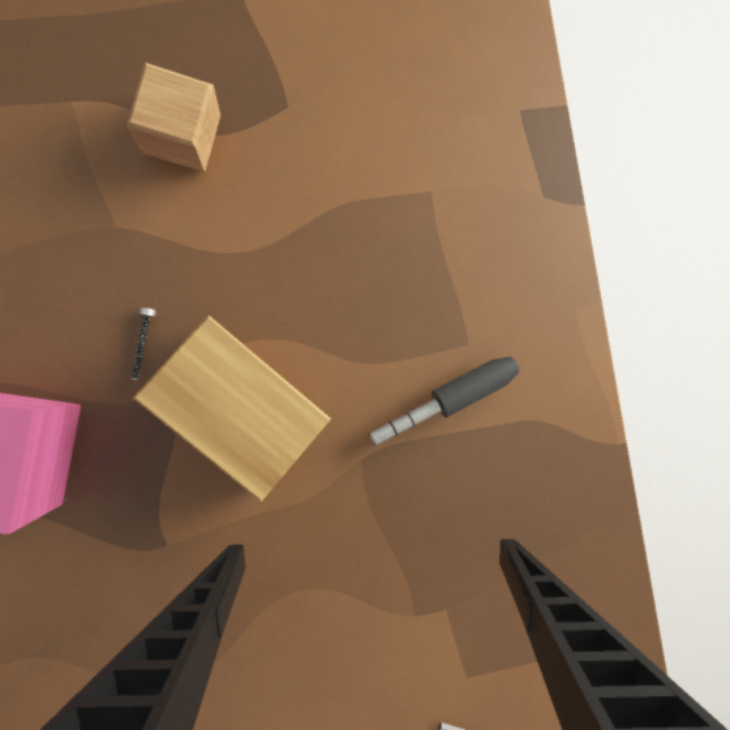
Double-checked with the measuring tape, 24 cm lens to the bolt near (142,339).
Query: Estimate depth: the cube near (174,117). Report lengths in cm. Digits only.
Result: 22
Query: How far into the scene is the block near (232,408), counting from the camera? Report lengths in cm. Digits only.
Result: 22
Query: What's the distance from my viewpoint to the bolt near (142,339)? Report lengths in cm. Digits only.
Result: 24
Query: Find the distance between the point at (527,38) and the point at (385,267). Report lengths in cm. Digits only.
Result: 15
